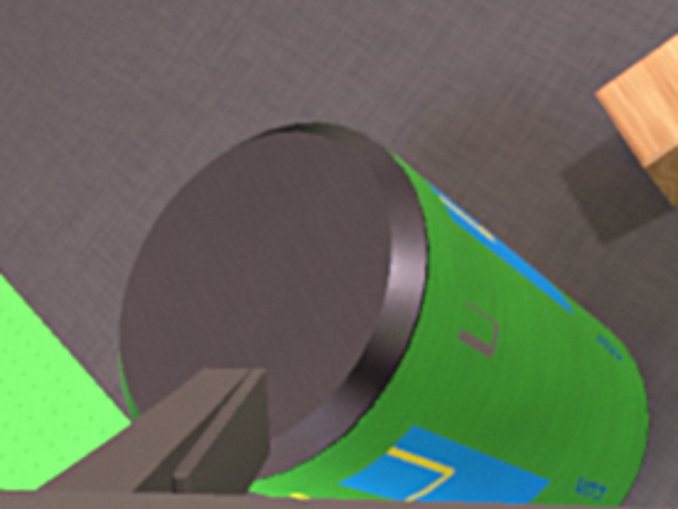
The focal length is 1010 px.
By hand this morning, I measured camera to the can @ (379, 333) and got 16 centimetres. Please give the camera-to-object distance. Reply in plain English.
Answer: The distance between the lens and the can @ (379, 333) is 16 centimetres.
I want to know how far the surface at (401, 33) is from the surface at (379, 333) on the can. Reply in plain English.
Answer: The vector from the surface at (379, 333) on the can to the surface at (401, 33) has a length of 21.2 centimetres.
